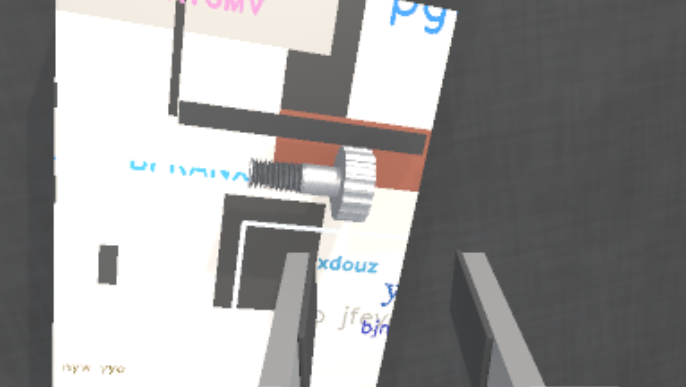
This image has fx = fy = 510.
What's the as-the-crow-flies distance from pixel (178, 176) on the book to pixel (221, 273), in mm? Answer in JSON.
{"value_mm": 38}

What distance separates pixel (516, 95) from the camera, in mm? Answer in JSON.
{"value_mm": 204}

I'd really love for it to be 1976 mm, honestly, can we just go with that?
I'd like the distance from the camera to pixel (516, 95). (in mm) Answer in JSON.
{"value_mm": 204}

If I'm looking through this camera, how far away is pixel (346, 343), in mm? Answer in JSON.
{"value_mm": 198}

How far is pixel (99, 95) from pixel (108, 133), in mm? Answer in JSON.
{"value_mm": 12}

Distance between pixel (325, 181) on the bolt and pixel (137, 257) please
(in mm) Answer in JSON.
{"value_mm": 70}

